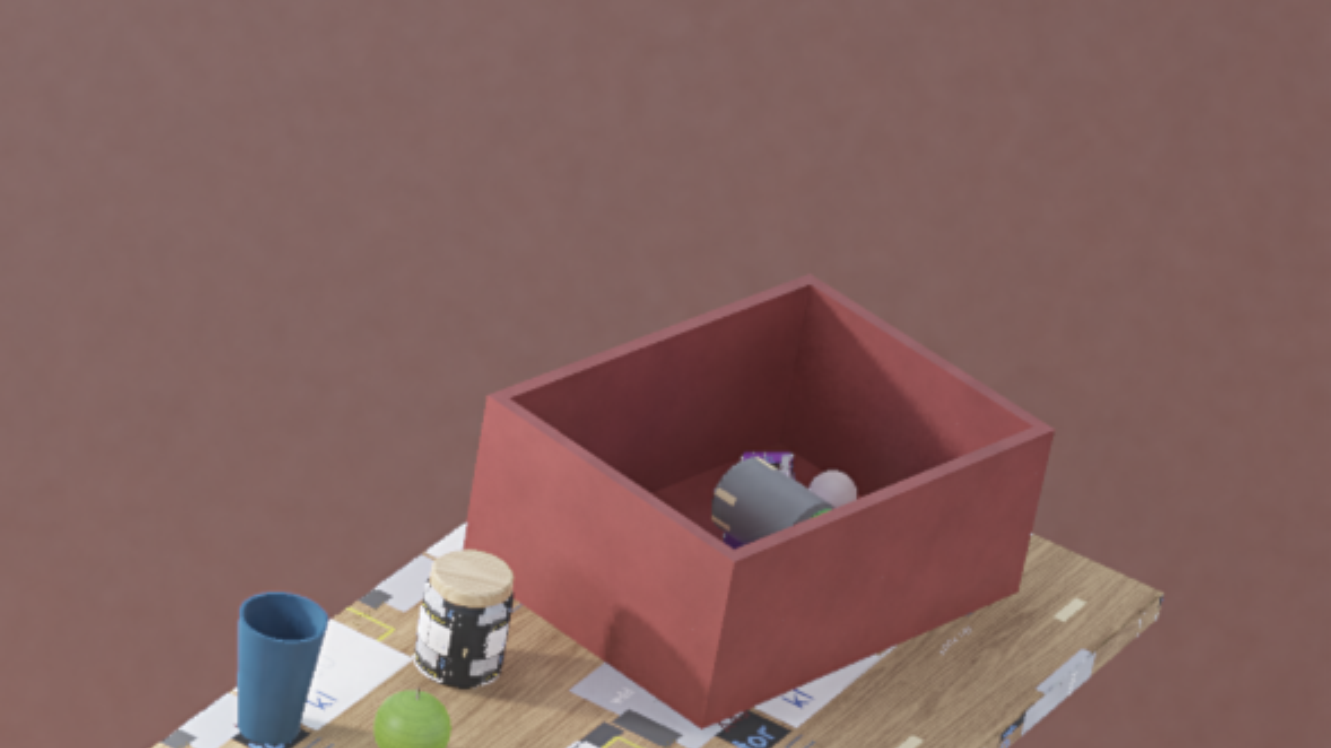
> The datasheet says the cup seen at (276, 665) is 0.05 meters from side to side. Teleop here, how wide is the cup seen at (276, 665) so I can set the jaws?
0.05 meters
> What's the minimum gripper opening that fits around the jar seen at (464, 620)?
approximately 0.06 meters
